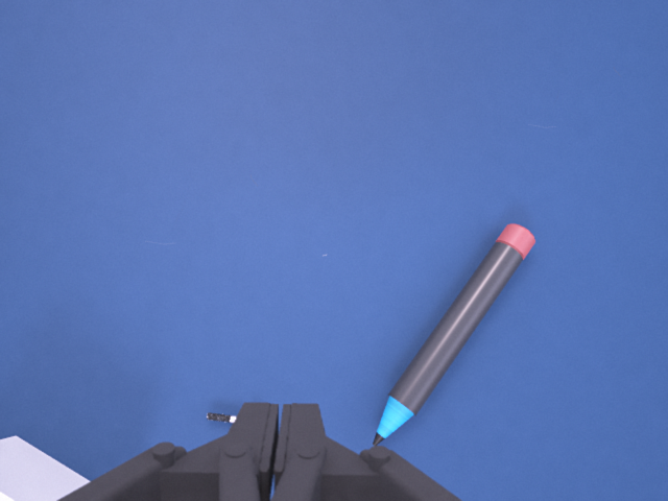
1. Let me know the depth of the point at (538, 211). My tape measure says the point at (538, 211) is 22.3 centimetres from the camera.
22.3 centimetres.
